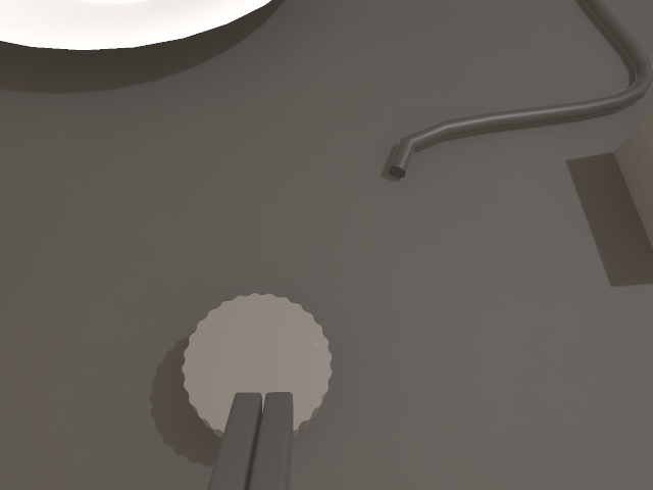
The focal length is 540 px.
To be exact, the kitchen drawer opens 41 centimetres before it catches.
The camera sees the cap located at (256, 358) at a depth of 14.2 centimetres.
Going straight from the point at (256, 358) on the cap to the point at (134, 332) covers 4.2 centimetres.
